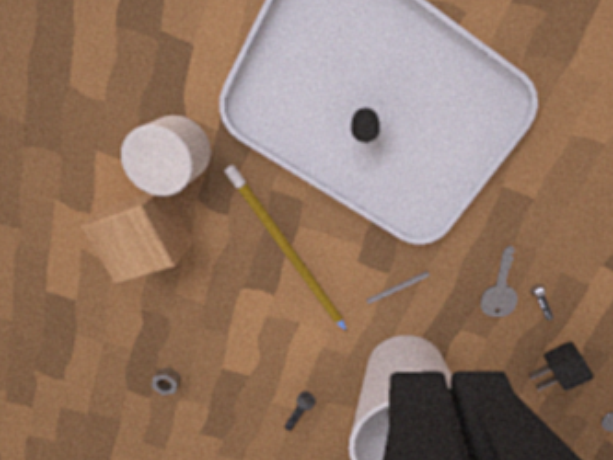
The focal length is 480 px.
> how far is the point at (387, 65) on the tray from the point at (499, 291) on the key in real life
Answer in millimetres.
~177 mm.
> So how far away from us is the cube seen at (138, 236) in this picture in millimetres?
~310 mm.
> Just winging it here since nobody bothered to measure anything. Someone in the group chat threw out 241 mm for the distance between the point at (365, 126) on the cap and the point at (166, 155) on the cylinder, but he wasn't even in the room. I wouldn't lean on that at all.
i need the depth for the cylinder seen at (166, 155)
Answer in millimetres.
~293 mm.
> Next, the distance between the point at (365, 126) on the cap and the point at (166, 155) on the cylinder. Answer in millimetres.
~118 mm.
